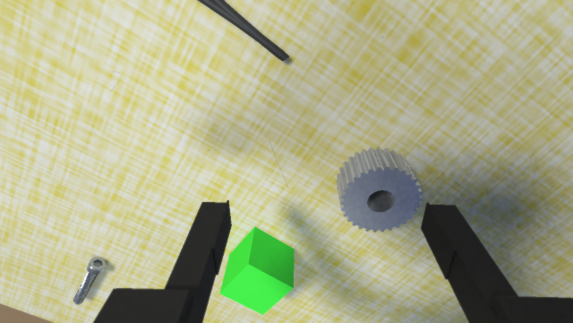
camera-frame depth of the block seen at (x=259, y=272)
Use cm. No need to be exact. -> 16 cm
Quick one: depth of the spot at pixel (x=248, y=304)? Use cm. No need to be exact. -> 17 cm
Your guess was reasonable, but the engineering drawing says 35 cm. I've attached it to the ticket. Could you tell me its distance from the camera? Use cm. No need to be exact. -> 35 cm
